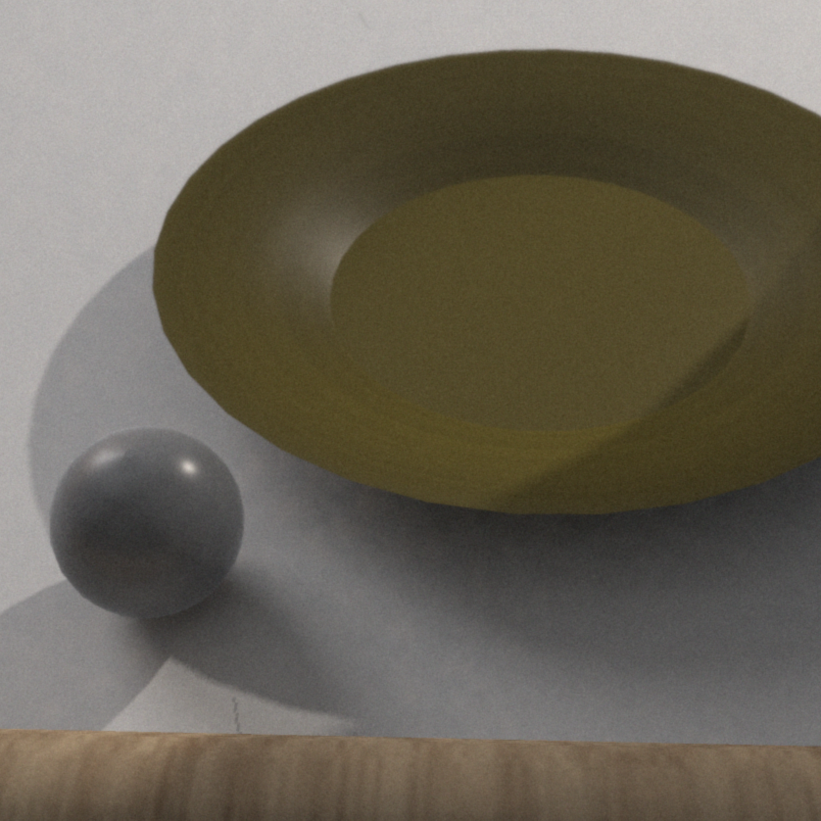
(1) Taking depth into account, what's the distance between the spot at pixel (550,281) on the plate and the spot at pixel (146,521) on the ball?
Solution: The distance from the spot at pixel (550,281) on the plate to the spot at pixel (146,521) on the ball is 0.11 m.
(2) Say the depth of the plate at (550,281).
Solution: The range from the camera to the plate at (550,281) is 0.256 m.
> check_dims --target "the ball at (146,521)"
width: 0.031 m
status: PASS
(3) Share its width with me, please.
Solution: The width of the ball at (146,521) is 0.031 m.
